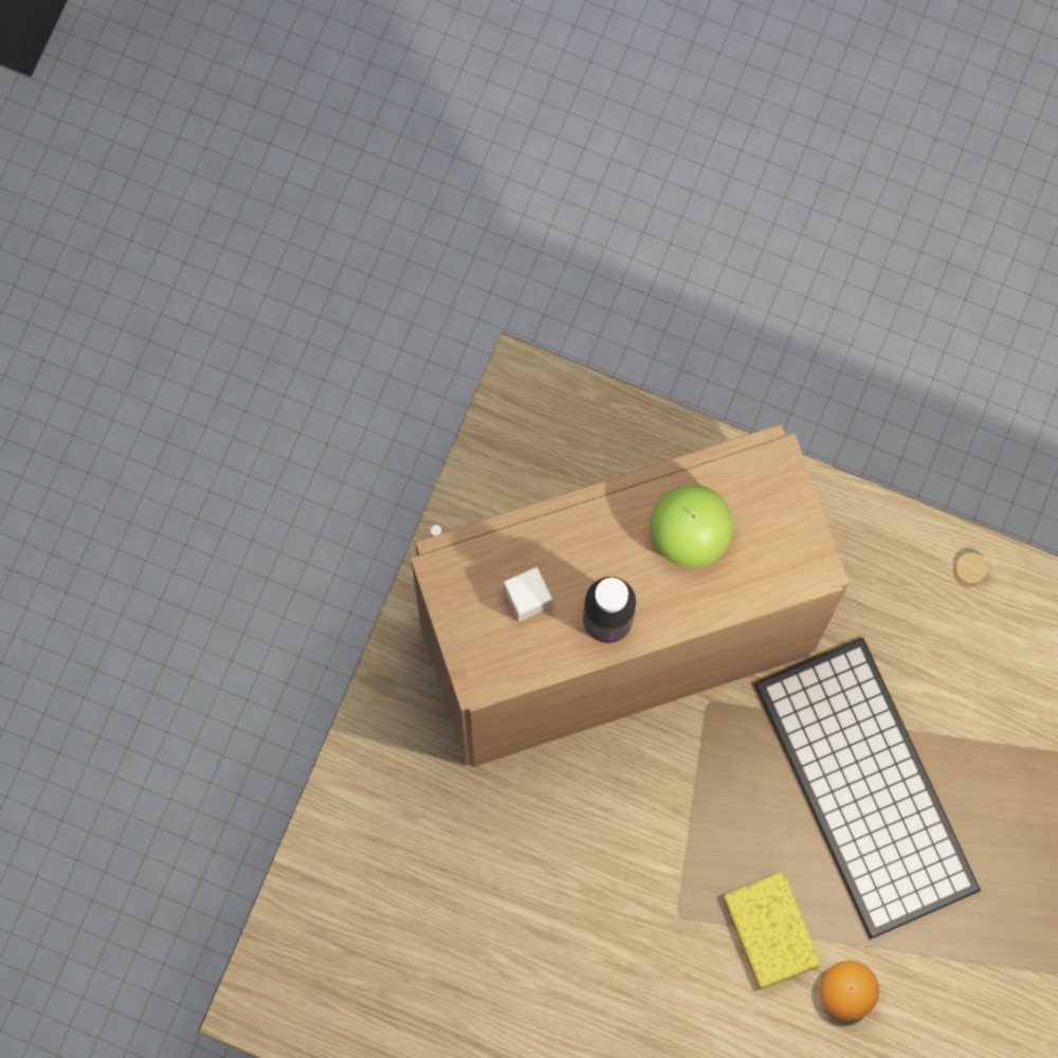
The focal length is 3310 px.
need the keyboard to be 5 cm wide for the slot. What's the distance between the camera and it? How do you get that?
Actual size ≈ 12.8 cm
Edge pixels: (813, 812), (920, 763)
Size in the image = sqrt((920 - 813)^2 + (812 - 763)^2) = 118 px
Depth = focal length * actual size / size in the image = 3310 * 12.8 / 118 = 359.1 cm
